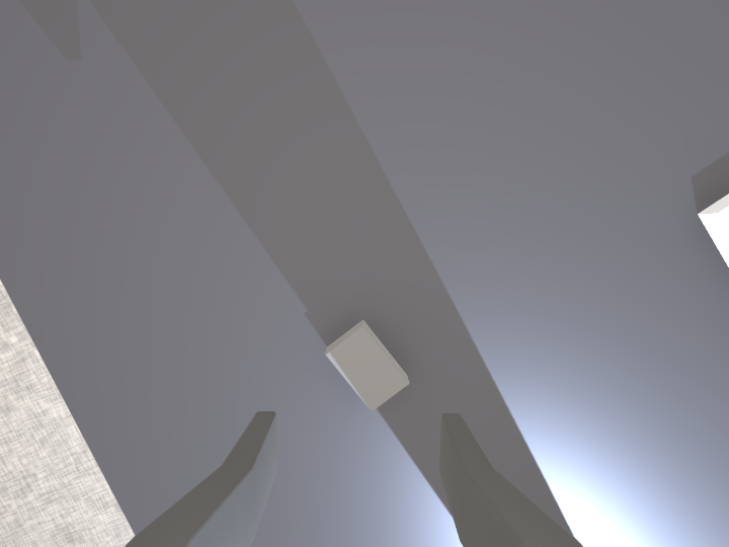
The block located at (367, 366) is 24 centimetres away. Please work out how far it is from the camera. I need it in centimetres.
24 cm
